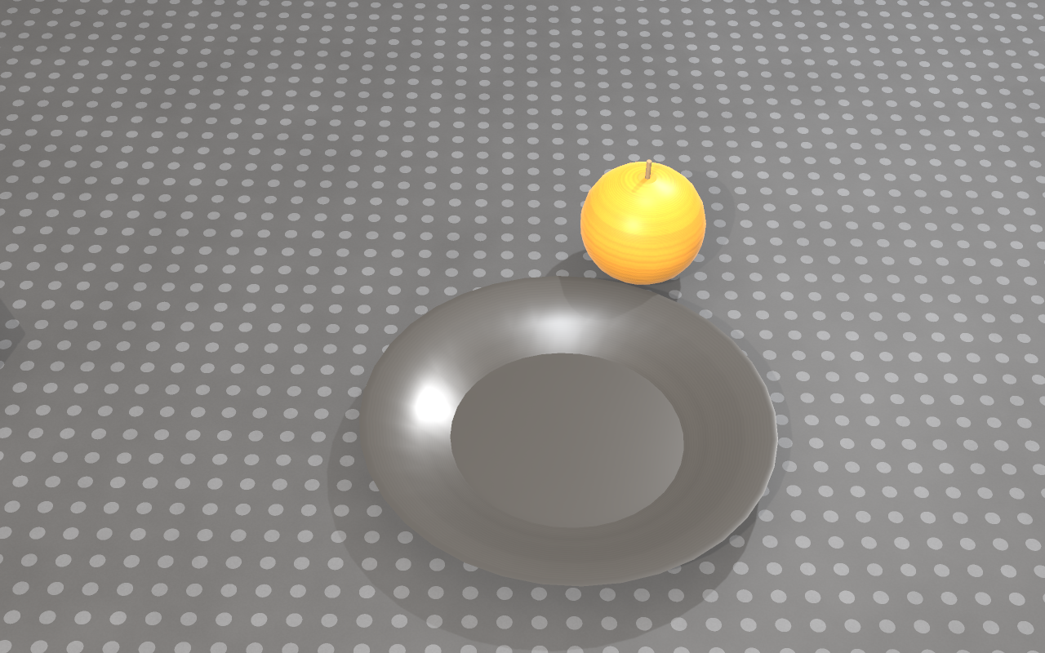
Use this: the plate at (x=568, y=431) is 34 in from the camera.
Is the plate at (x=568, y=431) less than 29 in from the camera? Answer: No.
